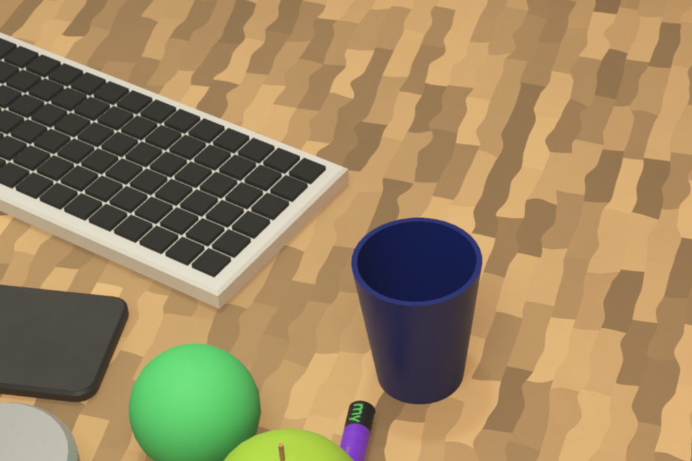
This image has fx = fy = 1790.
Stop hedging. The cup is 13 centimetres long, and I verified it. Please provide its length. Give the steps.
Physical size ≈ 13.0 cm, as given
No estimate is needed, so the answer is 13.0 cm.
